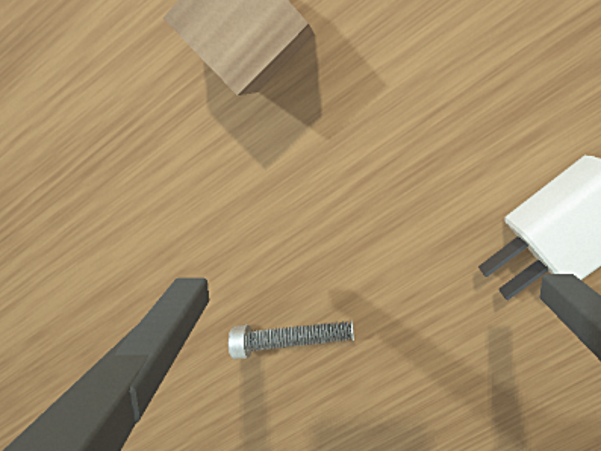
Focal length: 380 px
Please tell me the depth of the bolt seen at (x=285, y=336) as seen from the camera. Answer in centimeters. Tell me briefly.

Close to 15.8 cm.

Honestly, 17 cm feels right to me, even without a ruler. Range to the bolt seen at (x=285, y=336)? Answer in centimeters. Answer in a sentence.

It's about 15.8 cm away.

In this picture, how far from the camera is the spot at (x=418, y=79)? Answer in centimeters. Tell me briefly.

12.3 cm from the camera.

